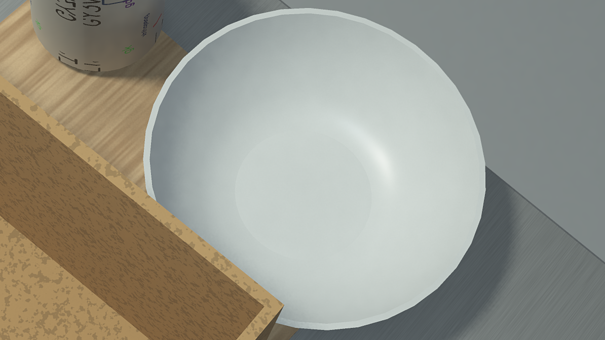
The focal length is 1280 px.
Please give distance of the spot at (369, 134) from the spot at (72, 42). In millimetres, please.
Just about 158 mm.
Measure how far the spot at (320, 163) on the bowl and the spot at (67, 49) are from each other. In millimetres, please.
Roughly 140 mm.
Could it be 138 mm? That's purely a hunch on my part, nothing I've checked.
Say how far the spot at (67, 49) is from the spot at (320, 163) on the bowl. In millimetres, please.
About 140 mm, straight-line.
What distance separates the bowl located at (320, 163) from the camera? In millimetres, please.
Depth: 662 mm.
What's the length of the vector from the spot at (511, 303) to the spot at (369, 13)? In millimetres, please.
My estimate is 1149 mm.
